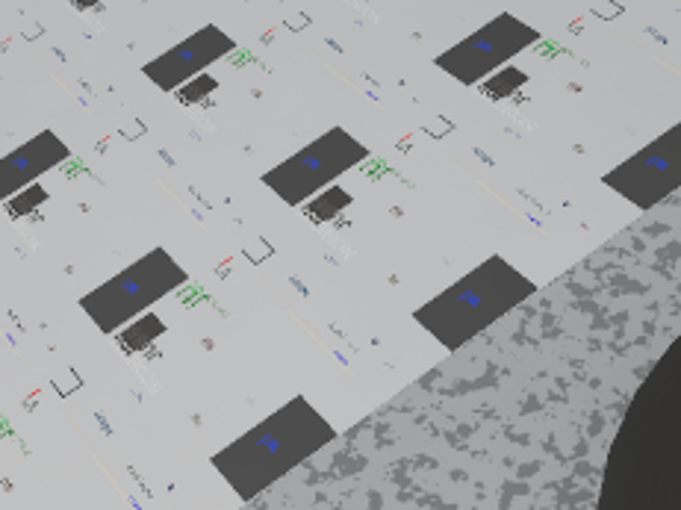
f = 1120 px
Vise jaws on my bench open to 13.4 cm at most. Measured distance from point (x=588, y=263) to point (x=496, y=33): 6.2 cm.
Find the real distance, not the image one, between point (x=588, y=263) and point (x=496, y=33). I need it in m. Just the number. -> 0.062
